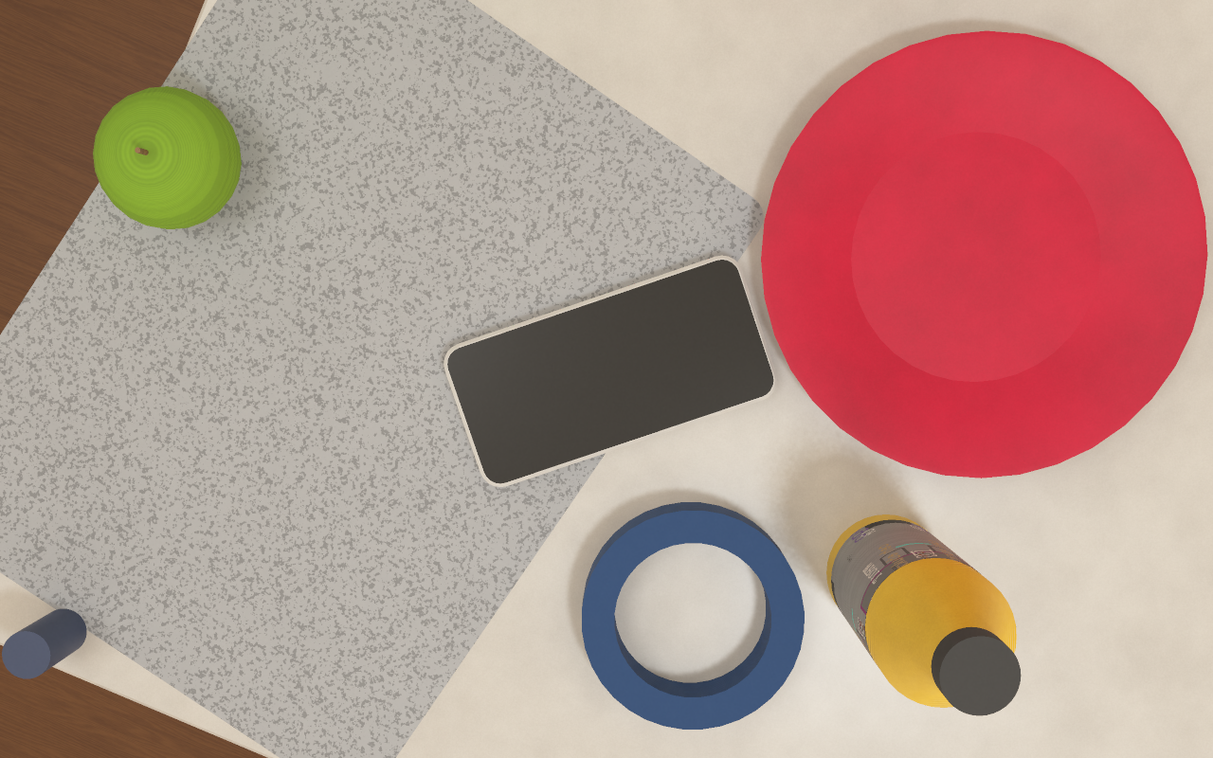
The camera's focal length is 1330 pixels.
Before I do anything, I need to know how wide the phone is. 7.3cm
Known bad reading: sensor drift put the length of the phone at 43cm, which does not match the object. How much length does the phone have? 15.2cm
